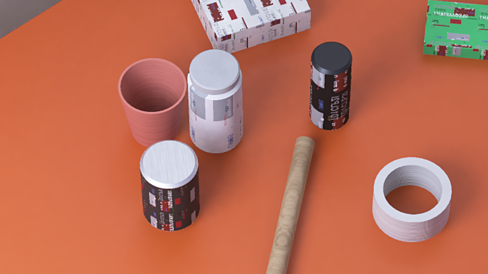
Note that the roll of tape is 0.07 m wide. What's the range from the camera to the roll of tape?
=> ~2.35 m
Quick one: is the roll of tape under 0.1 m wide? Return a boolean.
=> true
